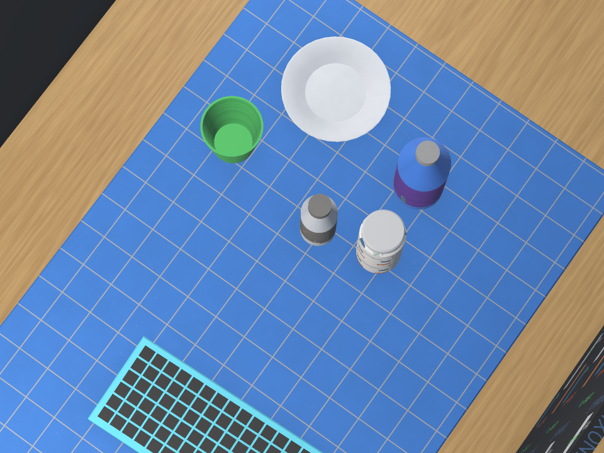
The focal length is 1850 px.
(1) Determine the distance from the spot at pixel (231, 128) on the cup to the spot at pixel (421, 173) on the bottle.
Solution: about 0.3 m
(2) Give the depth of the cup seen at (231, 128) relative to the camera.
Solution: about 2.5 m
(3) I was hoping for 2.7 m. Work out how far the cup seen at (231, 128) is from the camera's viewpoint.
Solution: about 2.5 m
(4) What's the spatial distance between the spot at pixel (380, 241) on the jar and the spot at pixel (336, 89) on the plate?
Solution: about 0.28 m
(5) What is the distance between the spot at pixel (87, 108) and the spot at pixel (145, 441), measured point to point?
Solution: about 0.97 m
